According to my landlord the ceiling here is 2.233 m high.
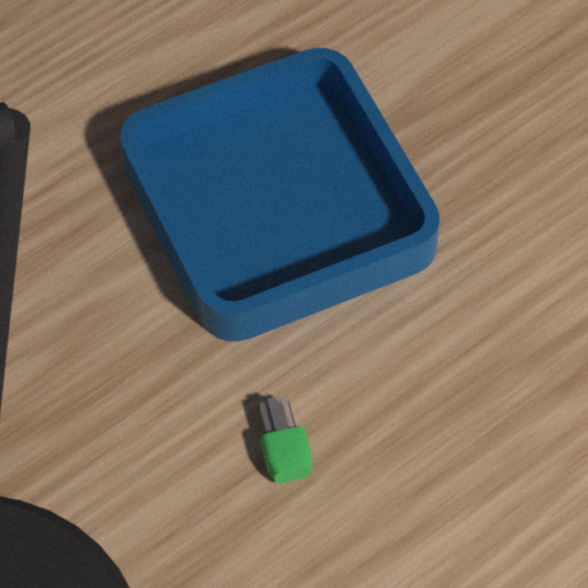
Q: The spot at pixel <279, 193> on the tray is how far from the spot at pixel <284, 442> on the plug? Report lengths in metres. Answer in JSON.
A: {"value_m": 0.125}
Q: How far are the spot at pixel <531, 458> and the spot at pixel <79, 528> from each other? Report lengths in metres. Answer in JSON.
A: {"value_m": 0.178}
